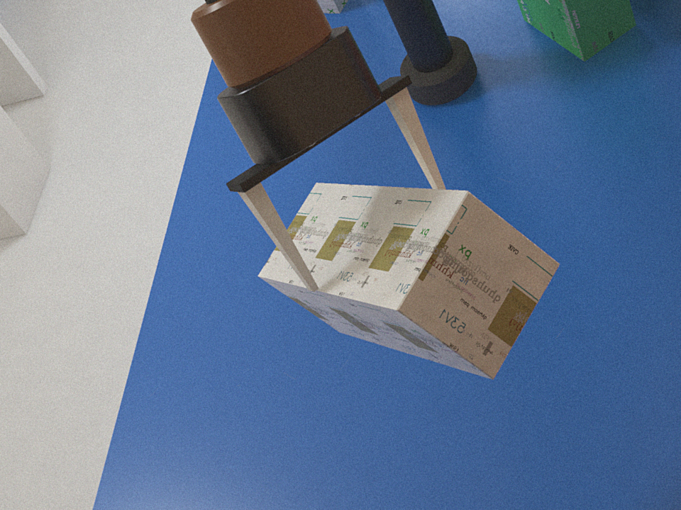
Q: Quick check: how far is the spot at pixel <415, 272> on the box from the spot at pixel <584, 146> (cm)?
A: 54.6 cm
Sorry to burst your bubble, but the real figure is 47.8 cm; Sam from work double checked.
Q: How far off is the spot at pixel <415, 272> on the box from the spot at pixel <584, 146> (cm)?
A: 47.8 cm
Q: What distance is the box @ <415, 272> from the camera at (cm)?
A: 58.3 cm
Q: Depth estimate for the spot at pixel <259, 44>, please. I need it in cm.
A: 60.5 cm
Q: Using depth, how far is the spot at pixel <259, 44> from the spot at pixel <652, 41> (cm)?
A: 56.6 cm
